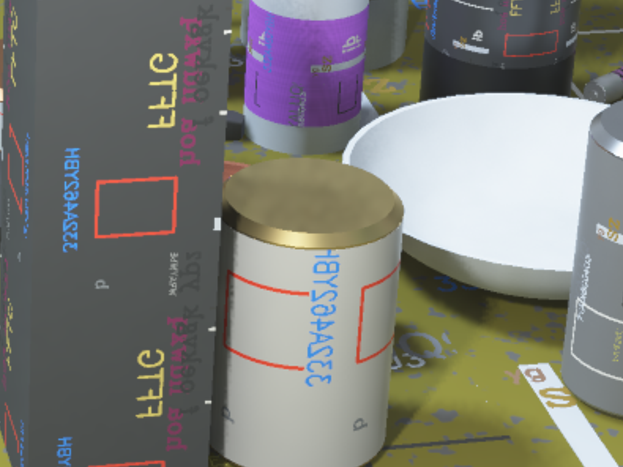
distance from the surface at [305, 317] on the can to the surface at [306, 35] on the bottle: 305 millimeters
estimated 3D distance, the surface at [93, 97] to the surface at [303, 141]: 381 millimeters
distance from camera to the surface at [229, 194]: 1097 millimeters
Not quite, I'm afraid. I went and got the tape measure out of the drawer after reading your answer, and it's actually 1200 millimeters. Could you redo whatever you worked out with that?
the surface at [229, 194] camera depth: 1200 millimeters
